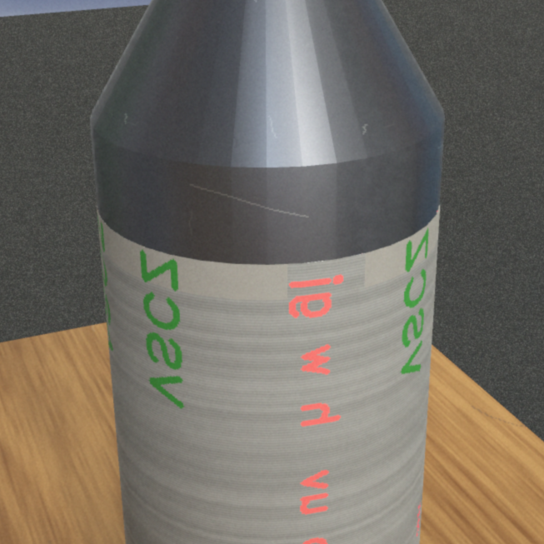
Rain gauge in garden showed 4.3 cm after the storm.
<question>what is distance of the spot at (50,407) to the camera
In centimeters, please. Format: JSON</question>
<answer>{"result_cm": 33.9}</answer>
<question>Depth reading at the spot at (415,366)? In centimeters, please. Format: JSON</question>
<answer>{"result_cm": 20.8}</answer>
